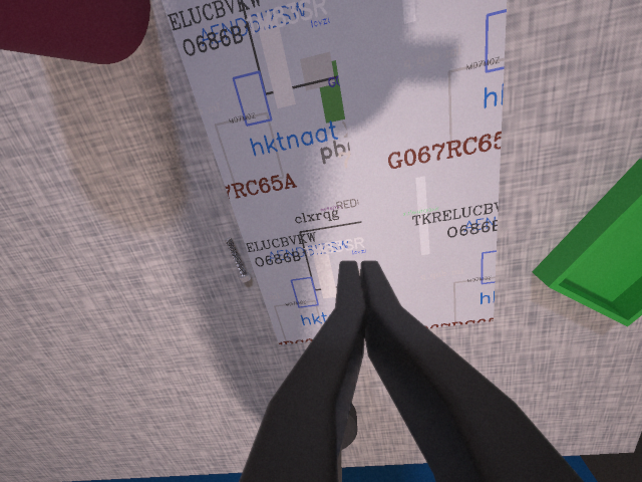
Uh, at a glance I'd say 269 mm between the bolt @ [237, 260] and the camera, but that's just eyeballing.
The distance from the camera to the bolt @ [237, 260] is 263 mm.
